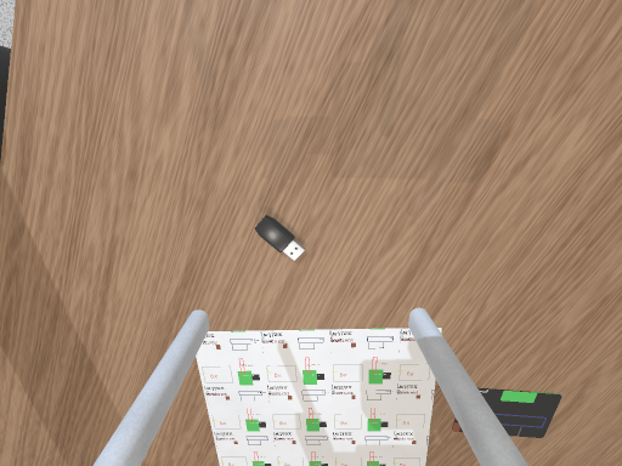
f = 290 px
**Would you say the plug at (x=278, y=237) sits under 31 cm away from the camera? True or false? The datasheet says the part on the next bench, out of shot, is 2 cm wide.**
True

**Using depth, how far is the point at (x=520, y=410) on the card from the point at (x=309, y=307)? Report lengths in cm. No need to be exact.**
About 22 cm

